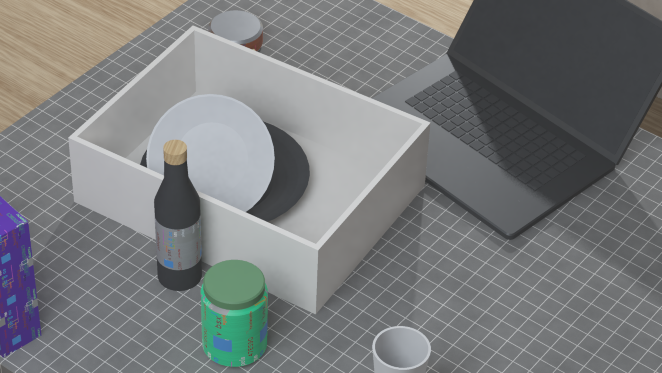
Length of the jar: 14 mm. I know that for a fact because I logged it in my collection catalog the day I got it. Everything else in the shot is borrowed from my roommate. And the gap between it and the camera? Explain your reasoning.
14 mm can't be right, so I'll go by the picture.
True size ≈ 13.9 cm
Edge pixels: (234, 260), (234, 366)
Size in pixels = 366 − 260 = 106 px
Focal length ≈ 1770 px
Distance = focal length × true size / size in pixels = 1770 × 13.9 / 106 = 232.1 cm
